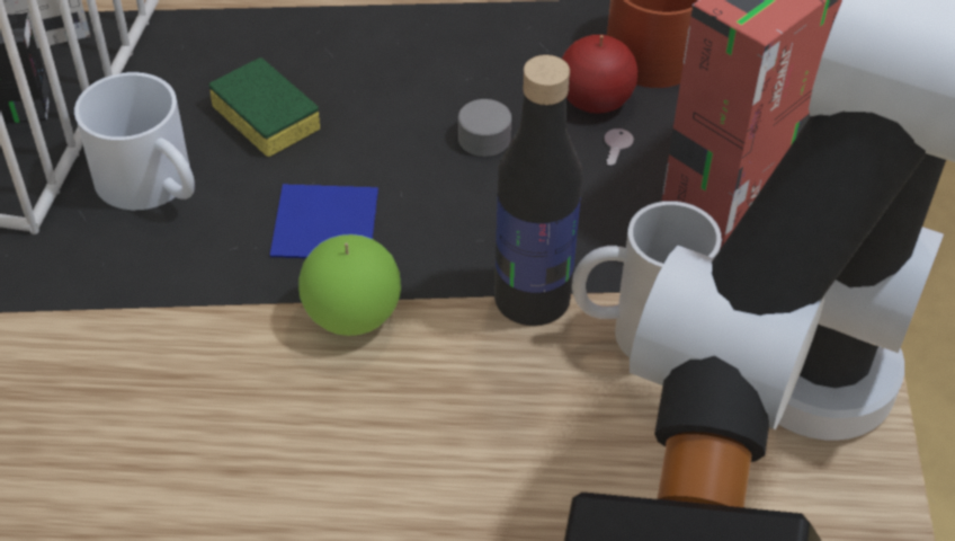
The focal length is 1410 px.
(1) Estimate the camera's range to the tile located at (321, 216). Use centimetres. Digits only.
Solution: 115.4
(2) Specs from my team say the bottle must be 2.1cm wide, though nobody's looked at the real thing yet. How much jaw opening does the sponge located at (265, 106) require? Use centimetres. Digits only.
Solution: 6.1
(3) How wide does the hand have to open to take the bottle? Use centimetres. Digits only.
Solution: 5.8
